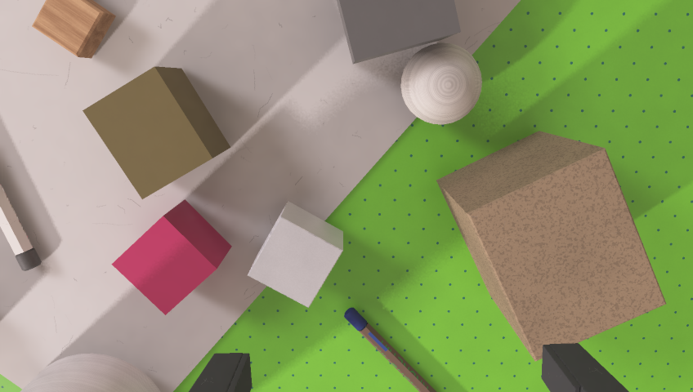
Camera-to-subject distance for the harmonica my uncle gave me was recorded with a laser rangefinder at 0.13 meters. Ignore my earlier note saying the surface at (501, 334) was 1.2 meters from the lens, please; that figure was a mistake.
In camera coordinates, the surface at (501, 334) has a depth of 0.32 meters.
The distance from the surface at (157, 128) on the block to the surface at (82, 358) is 0.157 meters.
